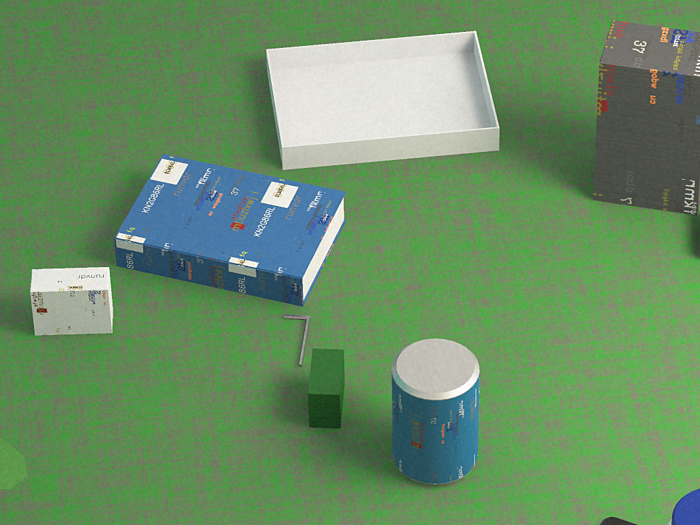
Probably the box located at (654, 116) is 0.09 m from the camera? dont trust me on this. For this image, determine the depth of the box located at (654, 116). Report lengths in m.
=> 2.9
